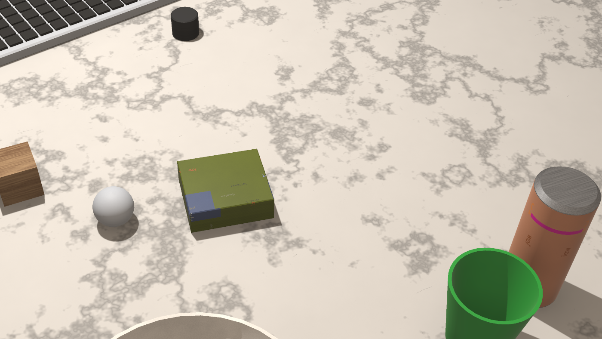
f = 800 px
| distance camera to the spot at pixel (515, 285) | 0.666 meters |
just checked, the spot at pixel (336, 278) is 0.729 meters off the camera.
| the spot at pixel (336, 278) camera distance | 0.729 meters |
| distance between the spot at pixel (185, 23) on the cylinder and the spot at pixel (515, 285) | 0.507 meters |
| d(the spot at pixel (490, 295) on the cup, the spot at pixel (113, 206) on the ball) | 0.348 meters |
